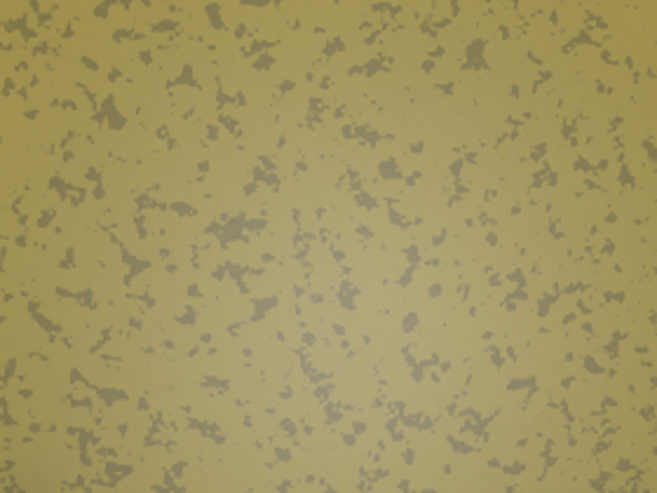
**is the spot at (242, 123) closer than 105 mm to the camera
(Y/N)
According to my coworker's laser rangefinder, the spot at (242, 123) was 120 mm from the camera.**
N

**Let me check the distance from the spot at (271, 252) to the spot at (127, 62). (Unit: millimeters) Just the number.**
23

